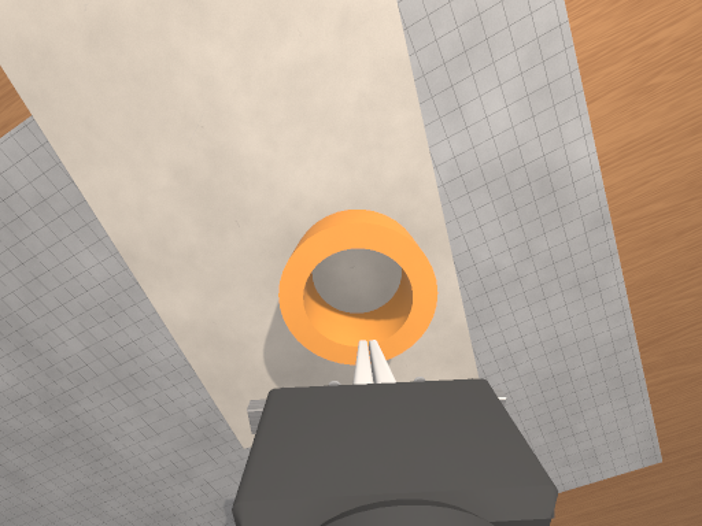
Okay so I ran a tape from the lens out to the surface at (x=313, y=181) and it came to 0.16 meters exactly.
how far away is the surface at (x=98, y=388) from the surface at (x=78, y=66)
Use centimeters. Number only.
20.6
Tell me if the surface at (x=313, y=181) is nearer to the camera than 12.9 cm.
No.
